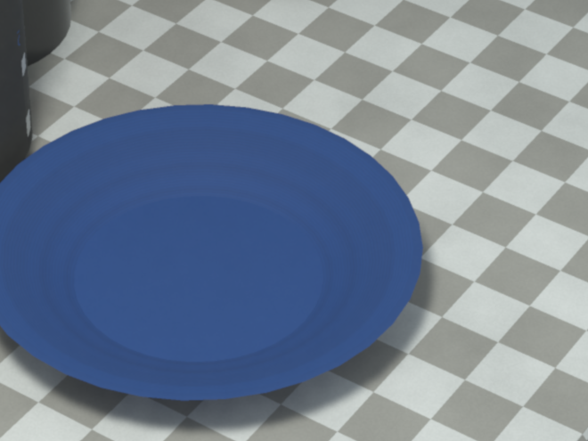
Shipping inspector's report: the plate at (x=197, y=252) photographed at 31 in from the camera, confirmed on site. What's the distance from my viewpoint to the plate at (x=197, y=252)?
31 in
